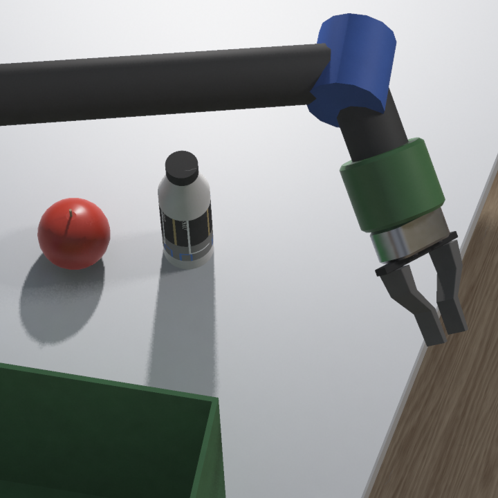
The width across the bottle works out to 0.05 meters.
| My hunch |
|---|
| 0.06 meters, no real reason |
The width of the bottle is 0.05 meters.
